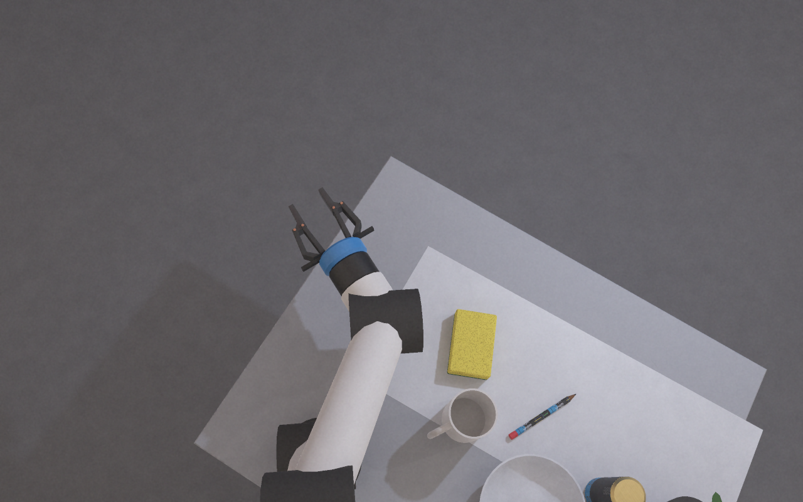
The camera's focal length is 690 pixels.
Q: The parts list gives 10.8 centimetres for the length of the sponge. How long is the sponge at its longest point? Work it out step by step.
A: True size = 10.8 cm (as stated)
There's nothing to calculate: the length is 10.8 cm.
